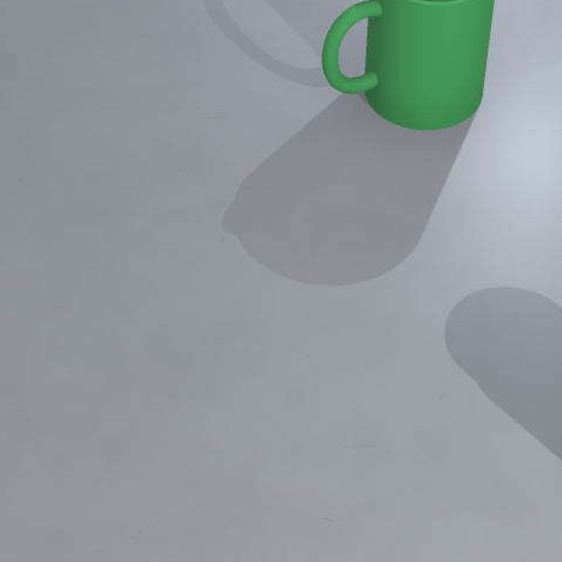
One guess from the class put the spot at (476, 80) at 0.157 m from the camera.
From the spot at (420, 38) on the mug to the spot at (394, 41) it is 0.019 m.
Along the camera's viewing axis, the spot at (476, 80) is 1.111 m out.
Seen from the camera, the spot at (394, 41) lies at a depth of 1.079 m.
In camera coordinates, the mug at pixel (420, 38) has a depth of 1.068 m.
